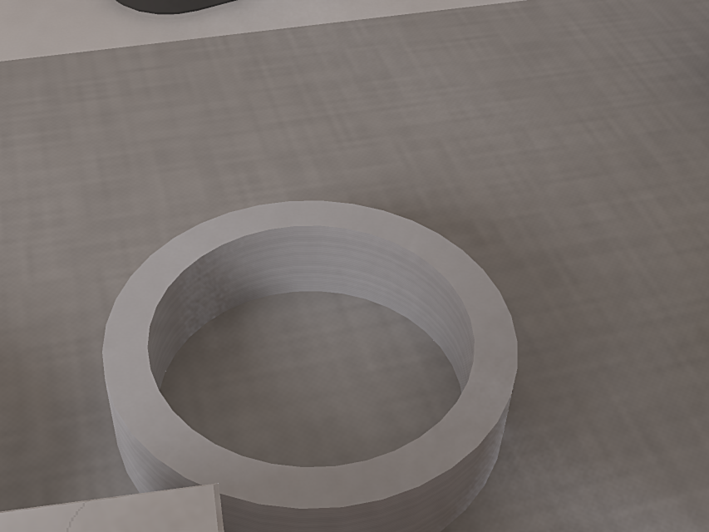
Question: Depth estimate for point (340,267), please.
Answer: 28.6 cm

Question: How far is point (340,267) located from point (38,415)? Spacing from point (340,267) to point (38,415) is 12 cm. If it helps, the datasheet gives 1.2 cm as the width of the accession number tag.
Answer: 12 cm

